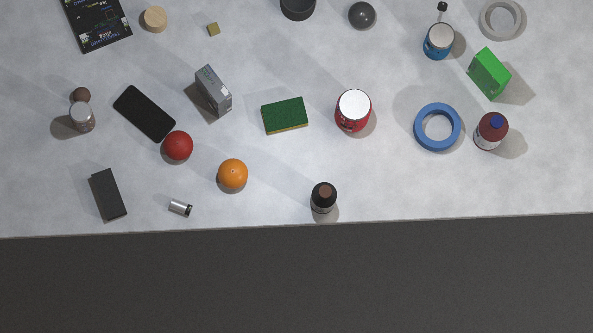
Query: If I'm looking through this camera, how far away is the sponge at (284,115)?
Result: 4.76 metres
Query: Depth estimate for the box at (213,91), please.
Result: 4.62 metres
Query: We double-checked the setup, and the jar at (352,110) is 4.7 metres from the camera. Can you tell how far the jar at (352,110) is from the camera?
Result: 4.7 metres
